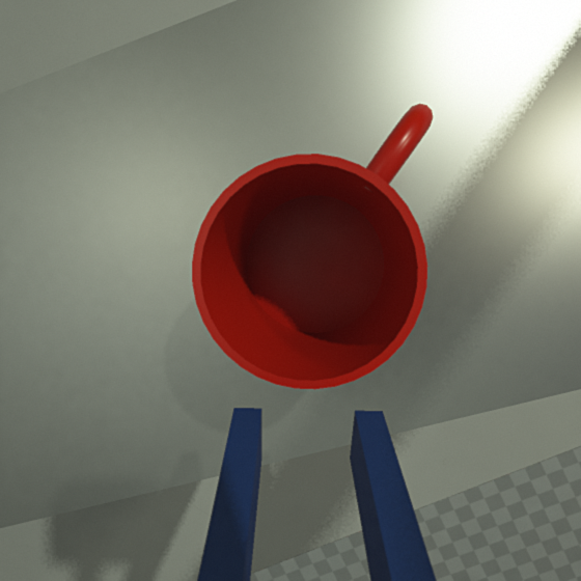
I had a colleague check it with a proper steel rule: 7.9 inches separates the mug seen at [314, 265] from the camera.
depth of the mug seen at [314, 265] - 7.9 inches.
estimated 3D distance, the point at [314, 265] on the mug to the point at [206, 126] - 3.6 inches.
